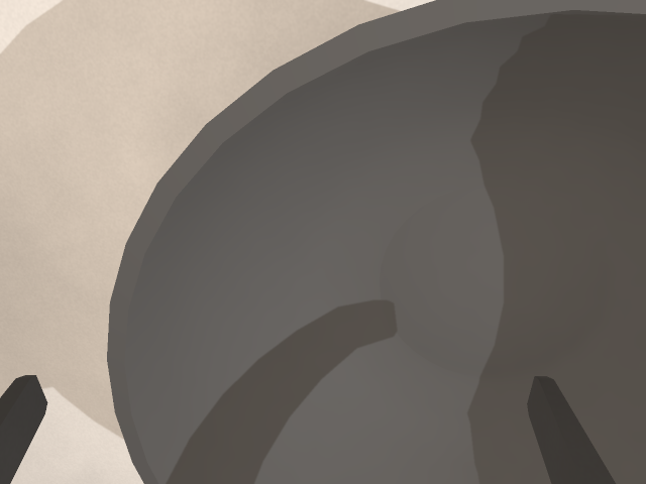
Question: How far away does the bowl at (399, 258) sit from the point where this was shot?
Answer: 0.128 m

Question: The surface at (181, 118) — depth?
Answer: 0.128 m

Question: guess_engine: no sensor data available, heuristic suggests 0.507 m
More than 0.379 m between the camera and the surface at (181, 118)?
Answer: no

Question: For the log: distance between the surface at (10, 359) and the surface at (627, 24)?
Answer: 0.178 m

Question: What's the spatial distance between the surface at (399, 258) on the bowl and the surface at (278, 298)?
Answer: 0.029 m

